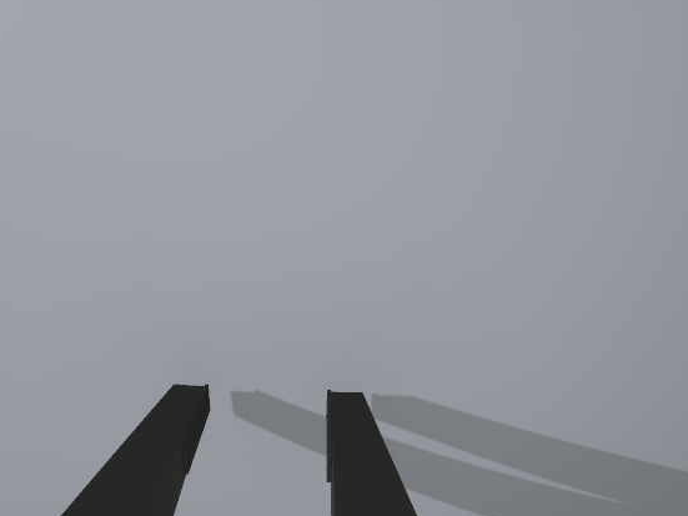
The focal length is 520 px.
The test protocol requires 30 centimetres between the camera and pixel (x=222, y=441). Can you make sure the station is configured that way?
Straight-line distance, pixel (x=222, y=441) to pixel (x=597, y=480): 10.4 centimetres.
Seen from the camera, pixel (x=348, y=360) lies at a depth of 11.1 centimetres.
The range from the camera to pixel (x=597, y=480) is 12.7 centimetres.
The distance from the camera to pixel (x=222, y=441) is 11.7 centimetres.
